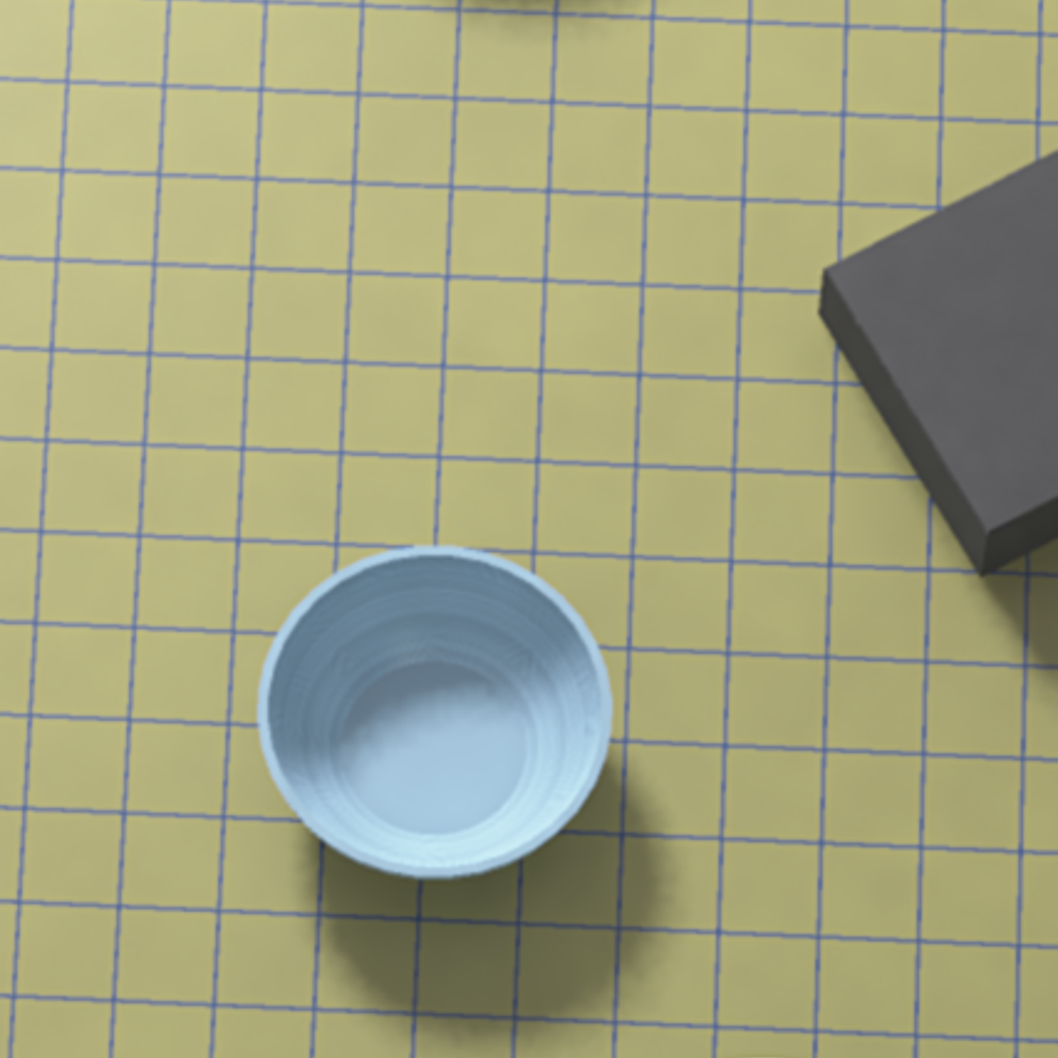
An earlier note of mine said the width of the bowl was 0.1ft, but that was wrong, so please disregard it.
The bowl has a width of 0.3ft.
